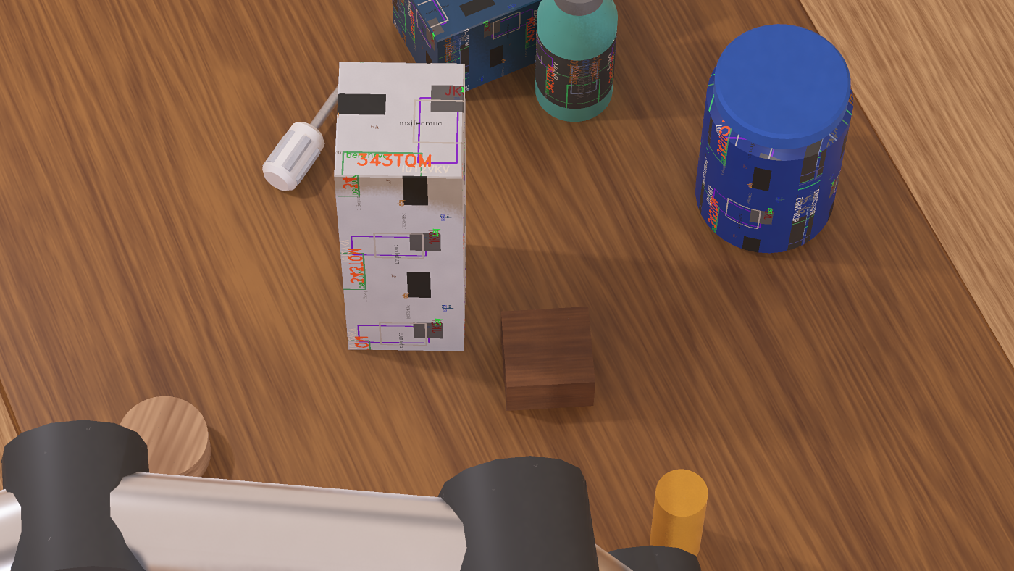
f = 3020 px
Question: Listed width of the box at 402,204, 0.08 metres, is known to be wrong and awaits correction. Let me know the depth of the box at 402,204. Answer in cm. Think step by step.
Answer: Real size ≈ 6.9 cm
Edge pixels: (337, 206), (466, 206)
Apparent size = 466 - 337 = 129 px
Distance = focal length × real size / apparent size = 3020 × 6.9 / 129 = 161.5 cm
